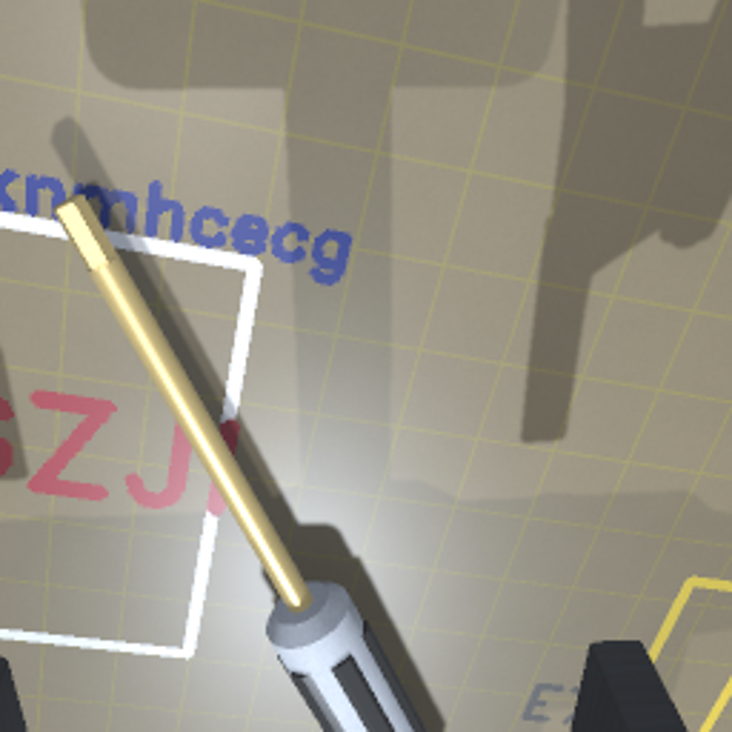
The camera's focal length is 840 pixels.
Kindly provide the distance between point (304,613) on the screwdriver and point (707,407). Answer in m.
0.084 metres

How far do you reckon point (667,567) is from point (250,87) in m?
0.123 metres

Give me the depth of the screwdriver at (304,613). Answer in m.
0.151 metres

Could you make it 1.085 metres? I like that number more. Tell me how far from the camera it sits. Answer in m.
0.151 metres

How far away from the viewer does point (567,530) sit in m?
0.167 metres

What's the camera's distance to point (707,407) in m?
0.16 metres

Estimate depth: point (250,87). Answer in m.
0.129 metres

